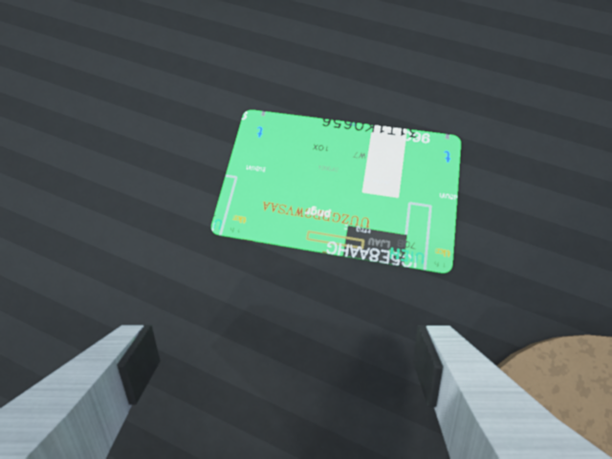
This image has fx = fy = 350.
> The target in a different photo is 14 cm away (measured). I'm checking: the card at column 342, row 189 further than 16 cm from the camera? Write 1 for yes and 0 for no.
0
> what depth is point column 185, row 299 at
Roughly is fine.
About 12 cm
